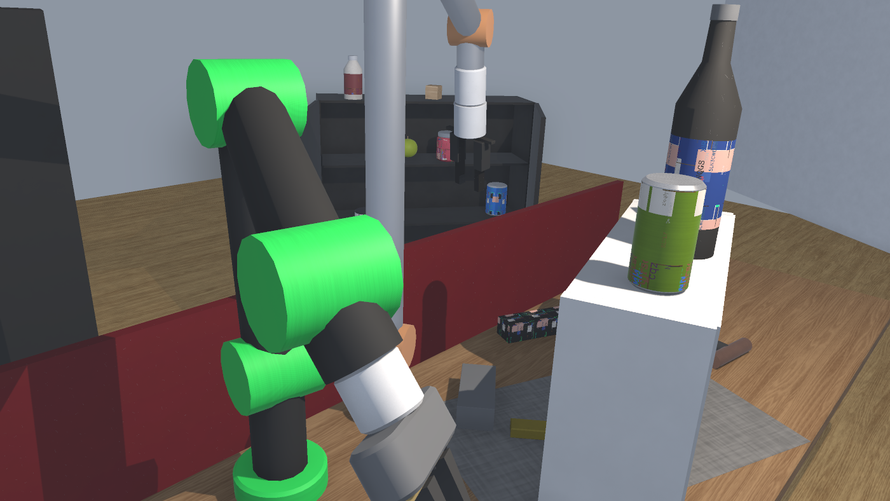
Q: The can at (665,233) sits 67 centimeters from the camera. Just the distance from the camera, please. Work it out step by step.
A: Distance ≈ 67.0 cm (as stated)
Answer: 67.0 cm
